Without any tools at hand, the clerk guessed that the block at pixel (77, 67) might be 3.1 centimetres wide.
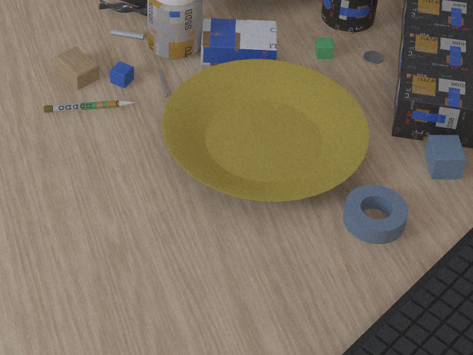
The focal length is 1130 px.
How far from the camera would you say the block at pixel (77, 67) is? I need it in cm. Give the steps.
True size ~ 3.6 cm
Edge pixels: (66, 79), (87, 56)
Size in the image = sqrt((87 - 66)**2 + (79 - 56)**2) = 31 px
Distance from the camera = focal length * true size / size in the image = 1130 * 3.6 / 31 = 131.2 cm
